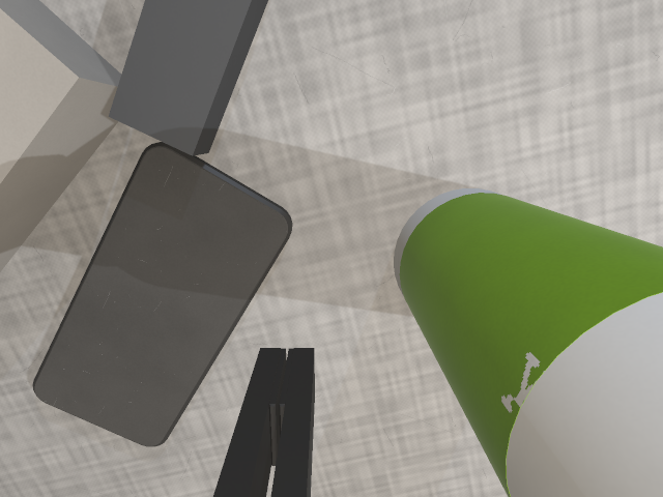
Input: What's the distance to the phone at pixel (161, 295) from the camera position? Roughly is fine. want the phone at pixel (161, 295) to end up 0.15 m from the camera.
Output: approximately 0.18 m
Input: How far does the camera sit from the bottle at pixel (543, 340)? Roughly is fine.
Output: approximately 0.07 m
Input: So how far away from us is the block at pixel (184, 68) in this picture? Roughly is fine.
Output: approximately 0.14 m
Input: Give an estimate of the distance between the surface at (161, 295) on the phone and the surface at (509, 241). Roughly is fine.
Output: approximately 0.15 m
